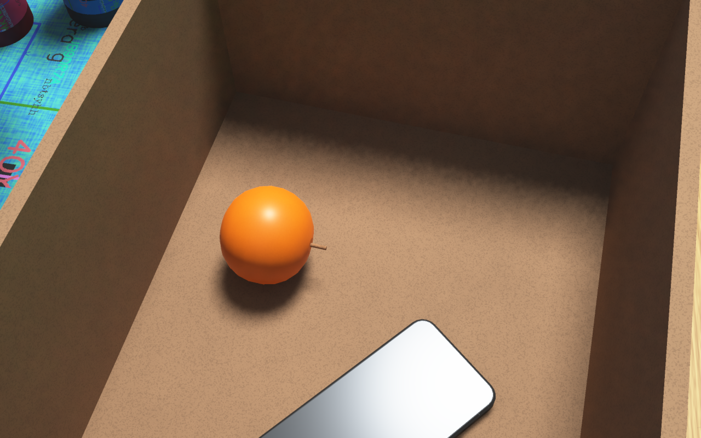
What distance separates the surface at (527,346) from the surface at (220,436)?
~193 mm
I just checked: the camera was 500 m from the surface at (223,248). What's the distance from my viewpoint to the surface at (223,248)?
That 500 m doesn't fit this picture. I'd estimate 502 mm.
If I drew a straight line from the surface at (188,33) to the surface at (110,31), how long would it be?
The distance is about 88 mm.
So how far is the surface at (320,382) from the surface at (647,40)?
I get 280 mm.
